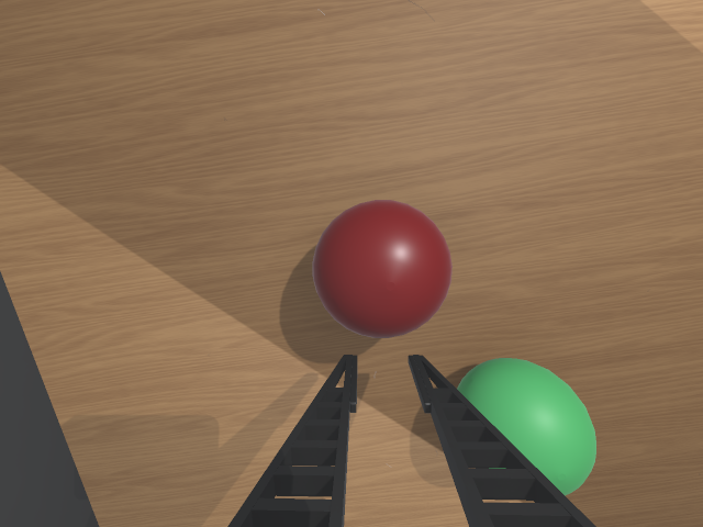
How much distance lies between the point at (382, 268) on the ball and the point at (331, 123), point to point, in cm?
9.9

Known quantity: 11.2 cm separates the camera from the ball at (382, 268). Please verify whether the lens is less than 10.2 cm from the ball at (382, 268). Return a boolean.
False

